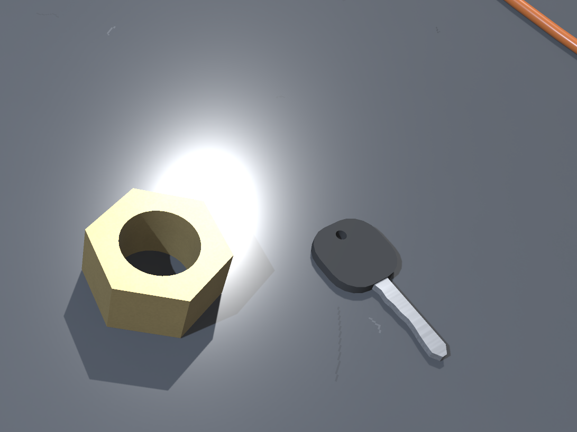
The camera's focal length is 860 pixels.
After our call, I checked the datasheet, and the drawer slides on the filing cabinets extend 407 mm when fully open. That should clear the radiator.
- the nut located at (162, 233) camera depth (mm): 272
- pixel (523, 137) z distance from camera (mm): 360
